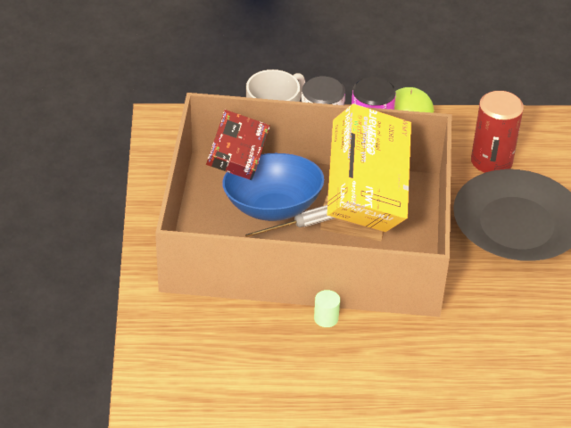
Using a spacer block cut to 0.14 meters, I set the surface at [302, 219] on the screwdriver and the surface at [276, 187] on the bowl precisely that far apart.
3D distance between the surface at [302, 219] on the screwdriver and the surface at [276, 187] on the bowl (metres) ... 0.14
